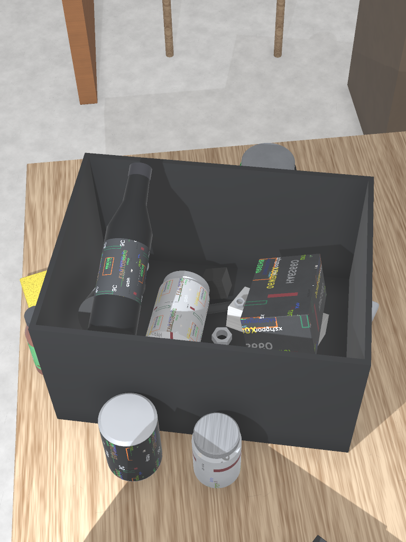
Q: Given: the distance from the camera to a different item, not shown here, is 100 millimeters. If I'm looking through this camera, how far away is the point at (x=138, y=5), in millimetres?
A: around 3126 millimeters
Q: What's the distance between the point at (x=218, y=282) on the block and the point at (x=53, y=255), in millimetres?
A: around 284 millimeters
